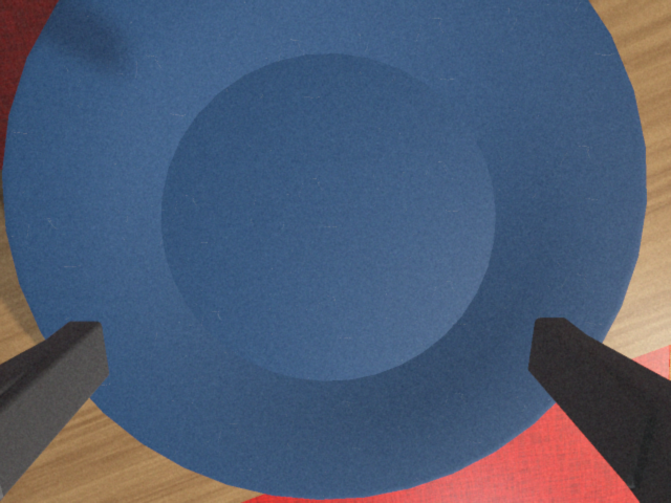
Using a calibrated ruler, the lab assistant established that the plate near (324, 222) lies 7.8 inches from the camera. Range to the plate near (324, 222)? 7.8 inches
